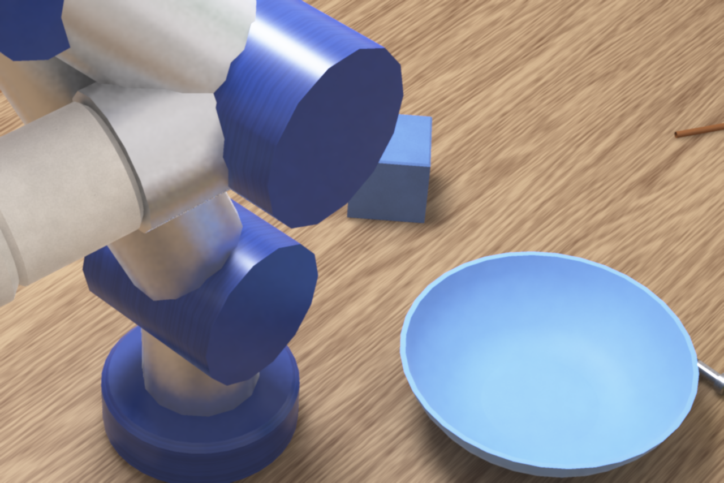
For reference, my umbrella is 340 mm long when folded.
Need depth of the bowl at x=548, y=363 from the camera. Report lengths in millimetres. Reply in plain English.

The range from the camera to the bowl at x=548, y=363 is 1075 mm.

